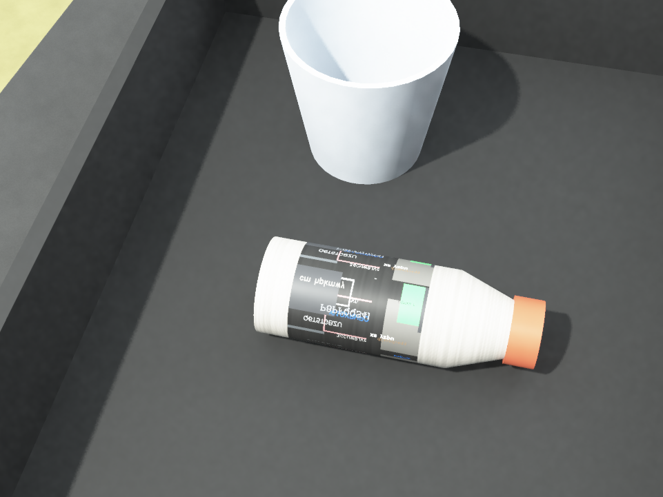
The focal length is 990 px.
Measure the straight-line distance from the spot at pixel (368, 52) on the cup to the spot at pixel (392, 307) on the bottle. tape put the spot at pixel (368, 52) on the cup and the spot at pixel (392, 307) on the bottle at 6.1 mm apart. 6.1 mm can't be right. It looks like about 162 mm.
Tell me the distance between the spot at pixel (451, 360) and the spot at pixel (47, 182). 234 mm
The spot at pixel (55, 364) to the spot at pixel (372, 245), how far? 159 mm
